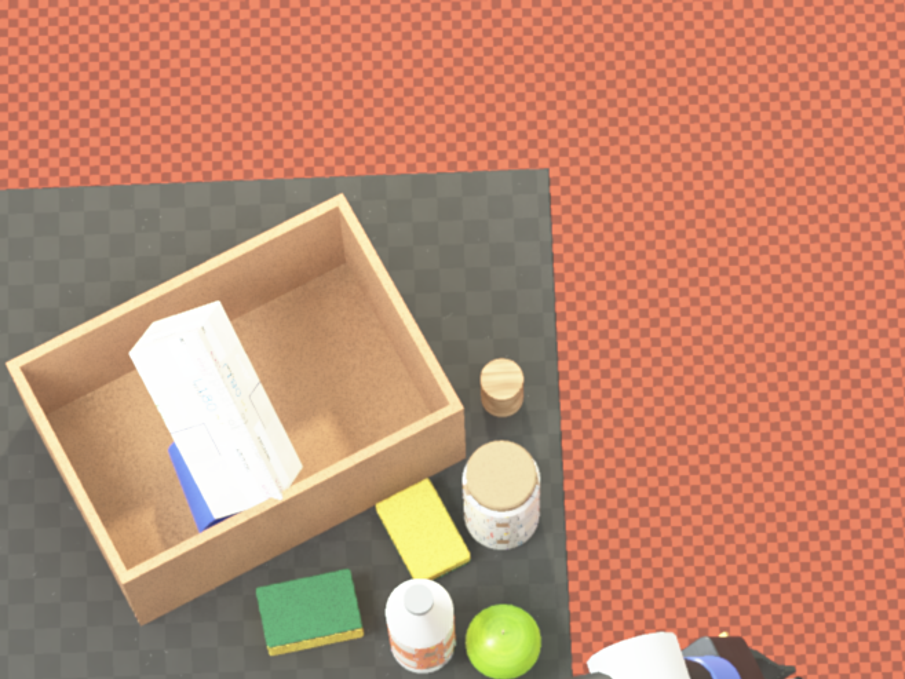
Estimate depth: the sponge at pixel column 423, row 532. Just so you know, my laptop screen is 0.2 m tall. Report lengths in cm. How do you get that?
True span ~ 9.7 cm
Opposite edges: (401, 492), (445, 573)
Span in pixels = sqrt((445 - 401)**2 + (573 - 492)**2) = 92 px
Focal length ~ 3390 px
Depth = focal length * true span / span in pixels = 3390 * 9.7 / 92 = 357.4 cm
